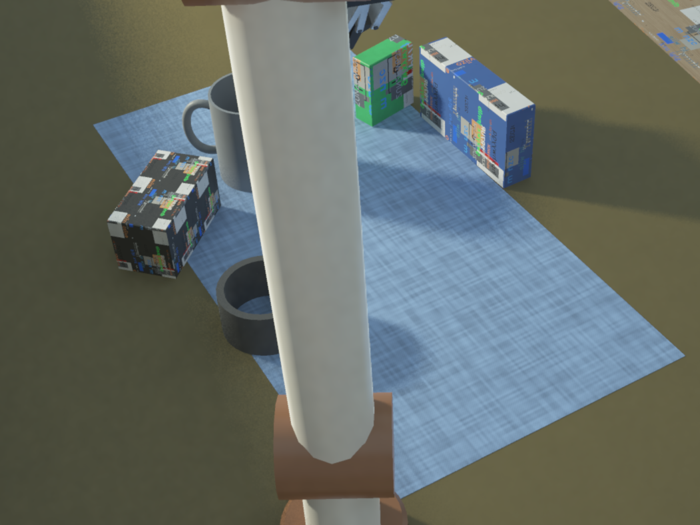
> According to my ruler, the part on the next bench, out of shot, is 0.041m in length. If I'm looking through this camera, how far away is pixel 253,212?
1.245m
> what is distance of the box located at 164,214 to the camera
1.144m
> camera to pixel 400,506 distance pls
0.902m
